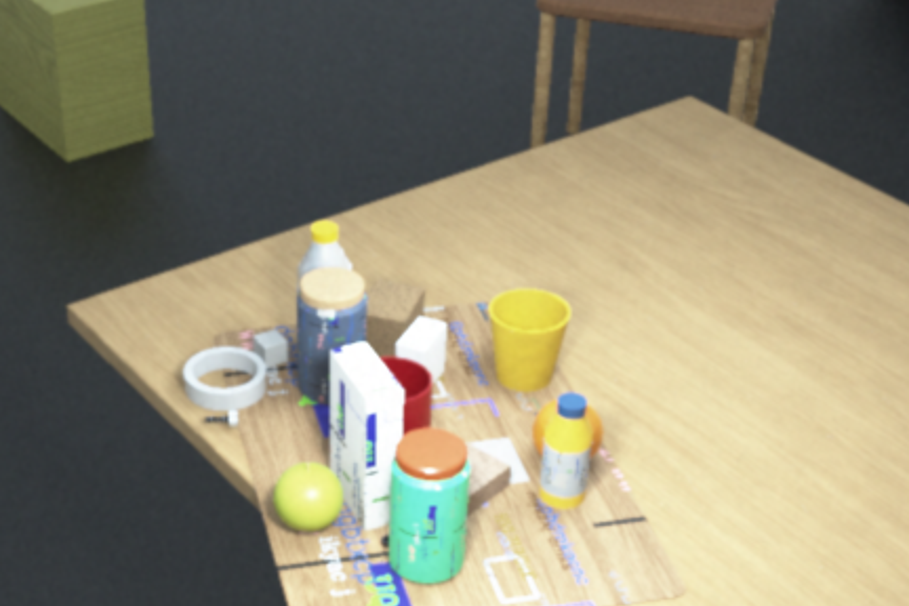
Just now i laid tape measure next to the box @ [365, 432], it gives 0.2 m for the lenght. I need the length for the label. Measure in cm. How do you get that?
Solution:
Real span ≈ 20.0 cm (your figure)
Answer: 20.0 cm
